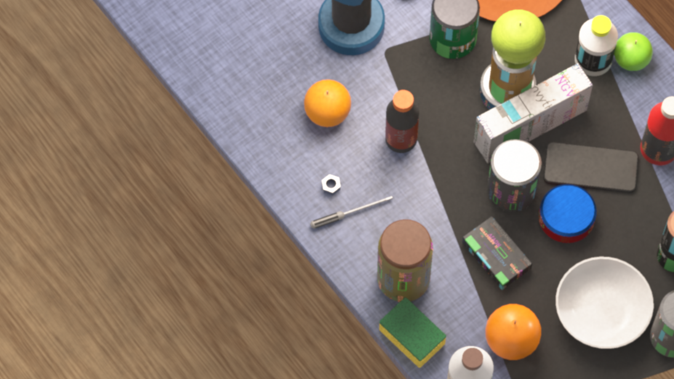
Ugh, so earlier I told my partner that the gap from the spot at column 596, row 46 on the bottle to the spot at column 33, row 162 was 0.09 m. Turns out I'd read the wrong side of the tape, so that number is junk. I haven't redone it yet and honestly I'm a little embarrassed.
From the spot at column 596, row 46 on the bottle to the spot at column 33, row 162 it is 1.22 m.
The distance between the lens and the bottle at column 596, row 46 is 3.45 m.
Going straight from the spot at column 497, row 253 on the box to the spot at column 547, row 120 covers 0.22 m.
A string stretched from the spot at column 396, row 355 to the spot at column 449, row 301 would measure 0.12 m.
